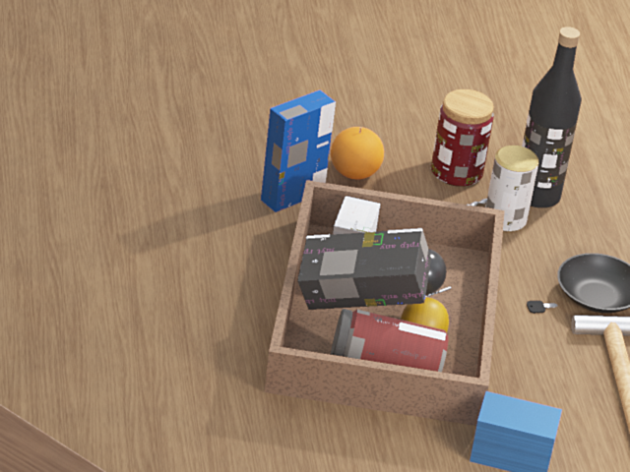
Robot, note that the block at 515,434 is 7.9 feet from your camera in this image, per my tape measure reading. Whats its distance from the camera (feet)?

7.9

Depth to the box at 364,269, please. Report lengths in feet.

8.3

